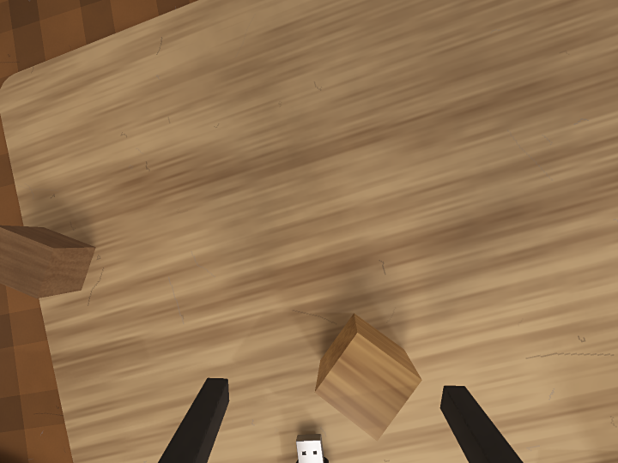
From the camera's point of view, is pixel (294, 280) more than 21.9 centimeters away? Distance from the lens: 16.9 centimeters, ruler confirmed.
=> No
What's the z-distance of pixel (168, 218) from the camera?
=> 18 centimeters
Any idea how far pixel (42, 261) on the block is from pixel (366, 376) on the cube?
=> 19.3 centimeters
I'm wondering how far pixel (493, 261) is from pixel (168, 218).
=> 20.2 centimeters
